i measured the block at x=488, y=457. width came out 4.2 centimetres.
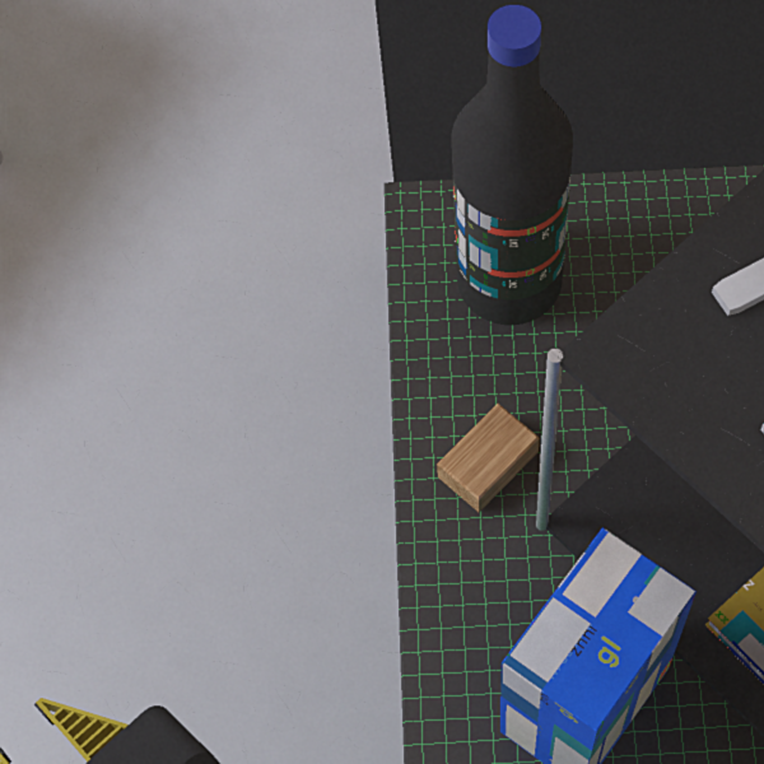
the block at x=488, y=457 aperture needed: 4.2 centimetres.
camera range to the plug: 90.8 centimetres.
